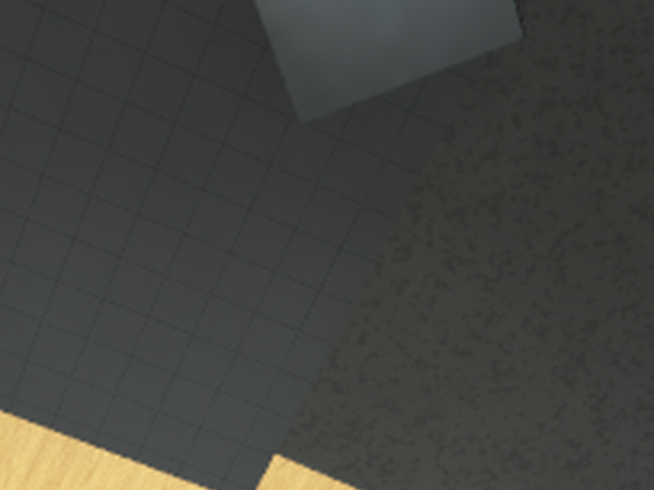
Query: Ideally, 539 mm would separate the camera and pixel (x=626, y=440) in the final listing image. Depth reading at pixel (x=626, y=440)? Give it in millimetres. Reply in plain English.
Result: Somewhere near 402 mm.
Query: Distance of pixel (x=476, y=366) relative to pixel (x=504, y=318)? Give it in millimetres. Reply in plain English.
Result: Somewhere around 21 mm.
